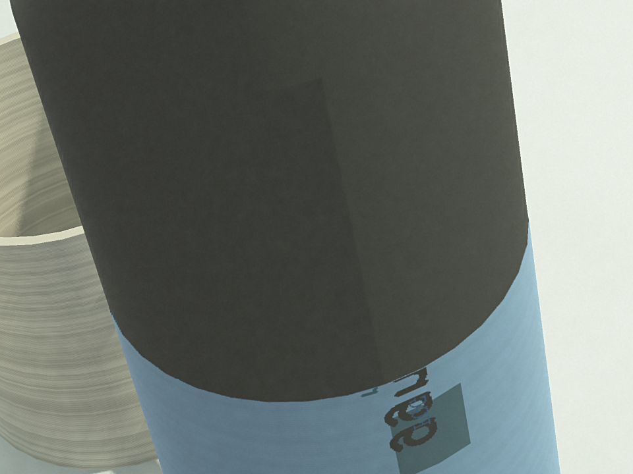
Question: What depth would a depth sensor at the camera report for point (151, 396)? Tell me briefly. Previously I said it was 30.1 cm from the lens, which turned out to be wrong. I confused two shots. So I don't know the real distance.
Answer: Maybe 43 cm.

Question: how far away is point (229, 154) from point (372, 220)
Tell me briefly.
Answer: Roughly 3.1 cm.

